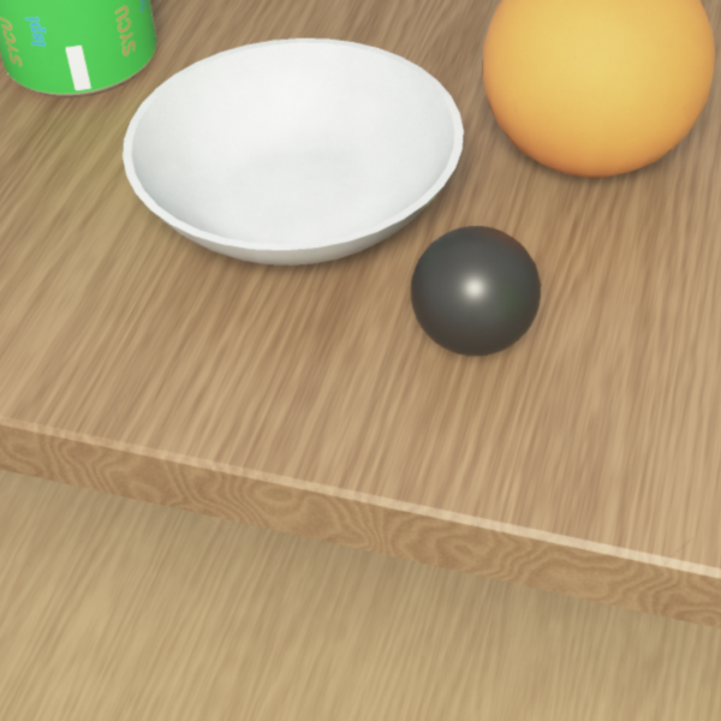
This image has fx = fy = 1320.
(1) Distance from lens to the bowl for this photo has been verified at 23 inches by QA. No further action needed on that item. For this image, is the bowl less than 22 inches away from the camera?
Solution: No.
